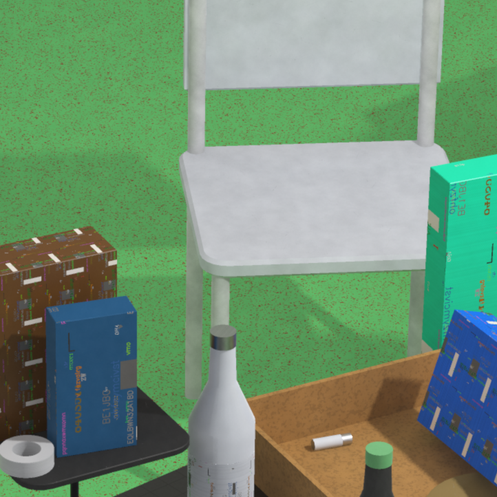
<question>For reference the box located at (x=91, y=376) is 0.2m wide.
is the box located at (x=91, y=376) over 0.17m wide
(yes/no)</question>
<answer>Yes.</answer>
